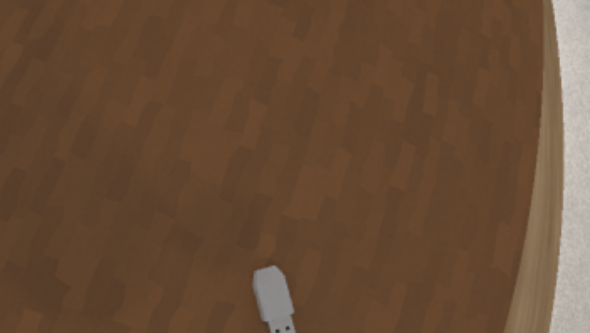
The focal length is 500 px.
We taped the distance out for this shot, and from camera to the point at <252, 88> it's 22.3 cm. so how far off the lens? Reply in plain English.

The scene depth at the point at <252, 88> is 22.3 cm.

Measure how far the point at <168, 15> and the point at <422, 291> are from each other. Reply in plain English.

In the real scene, the point at <168, 15> and the point at <422, 291> are separated by 17.1 cm, point to point.

